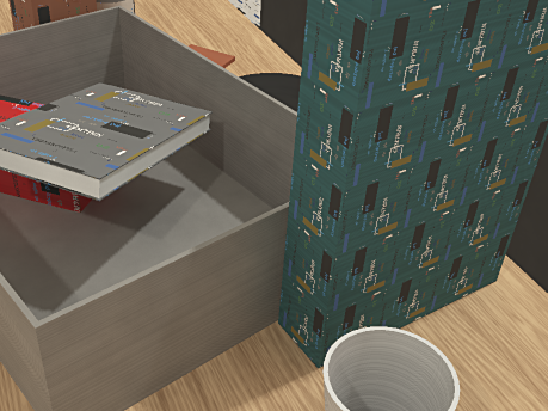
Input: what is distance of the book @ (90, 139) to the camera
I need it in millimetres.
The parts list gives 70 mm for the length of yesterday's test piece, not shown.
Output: 591 mm
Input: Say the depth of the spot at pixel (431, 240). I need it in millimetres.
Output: 546 mm
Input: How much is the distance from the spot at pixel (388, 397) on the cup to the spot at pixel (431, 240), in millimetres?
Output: 125 mm
